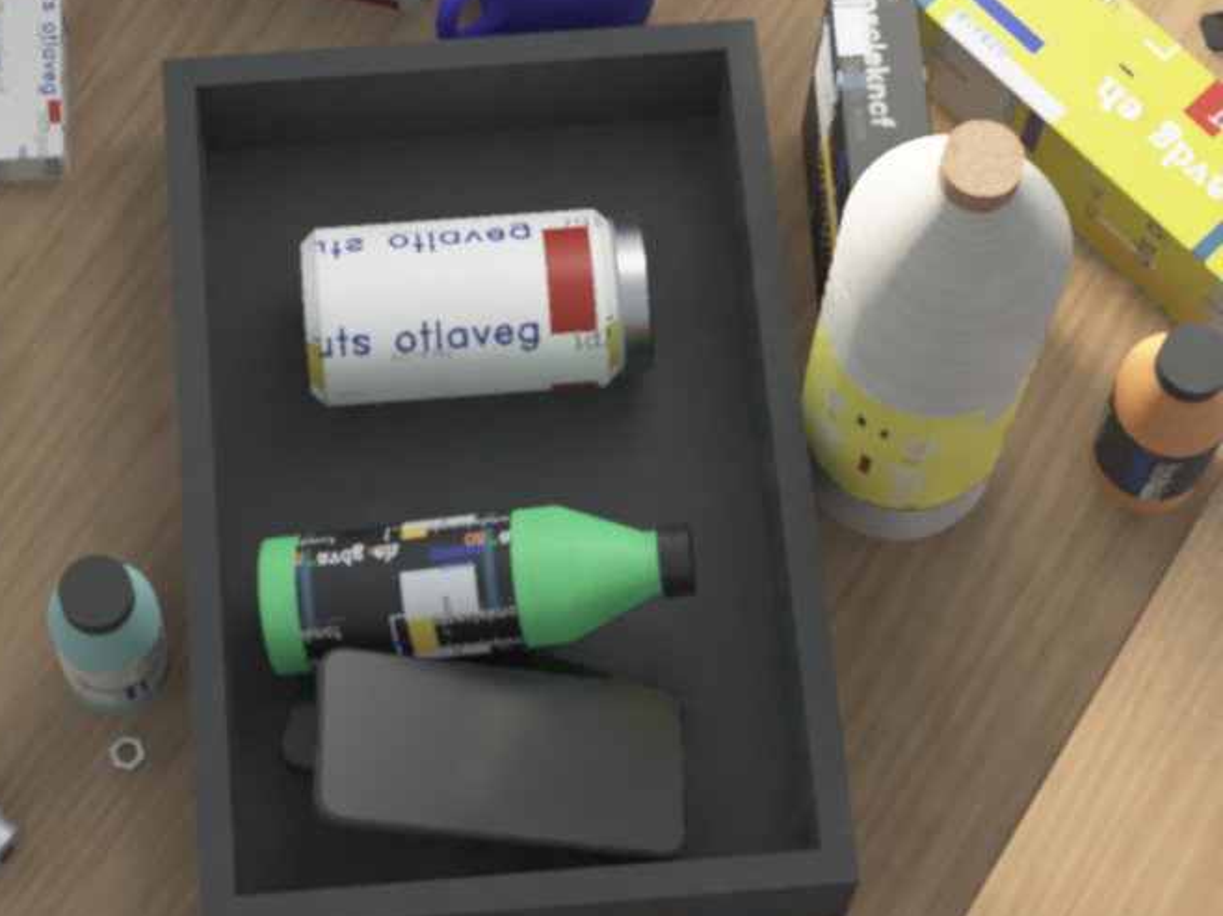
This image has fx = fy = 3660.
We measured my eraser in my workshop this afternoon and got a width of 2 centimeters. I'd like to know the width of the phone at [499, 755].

Around 7 centimeters across.

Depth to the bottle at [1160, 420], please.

That's 151 centimeters.

